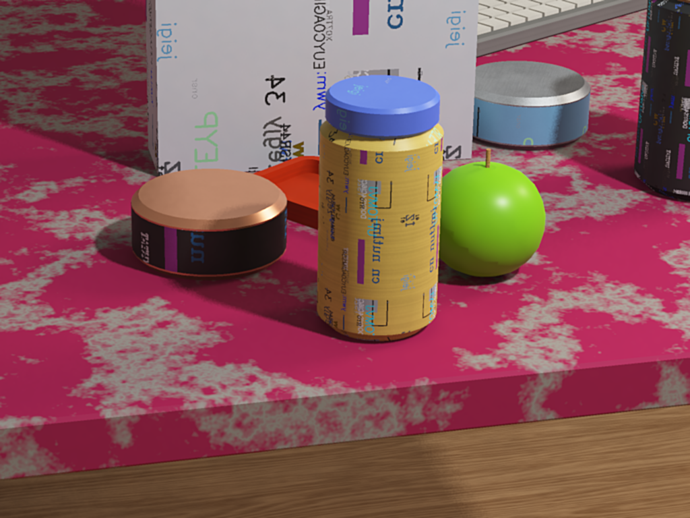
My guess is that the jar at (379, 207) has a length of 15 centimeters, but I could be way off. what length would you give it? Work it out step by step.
Depth ≈ 98.9 cm
Opposite edges: (378, 340), (382, 75)
Size in pixels = √((382 − 378)² + (340 − 75)²) = 265 px
Focal length ≈ 1980 px
Actual size = depth × size in pixels ÷ focal length = 98.9 × 265 ÷ 1980 = 13.2 cm
